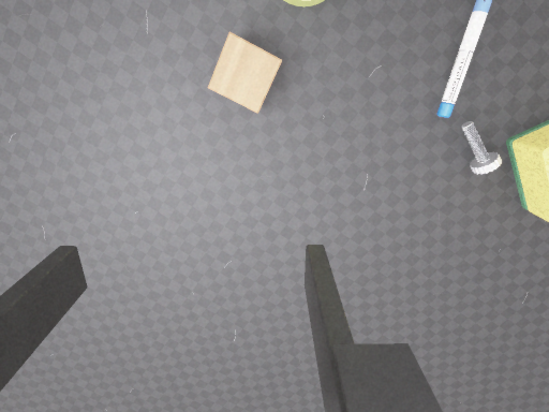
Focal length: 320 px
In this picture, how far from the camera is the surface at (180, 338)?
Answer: approx. 31.6 centimeters
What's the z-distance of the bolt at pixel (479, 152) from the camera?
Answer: approx. 23.3 centimeters
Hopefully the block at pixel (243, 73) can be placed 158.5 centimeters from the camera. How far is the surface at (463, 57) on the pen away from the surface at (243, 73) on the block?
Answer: approx. 14.5 centimeters
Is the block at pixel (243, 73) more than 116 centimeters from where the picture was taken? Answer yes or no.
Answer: no
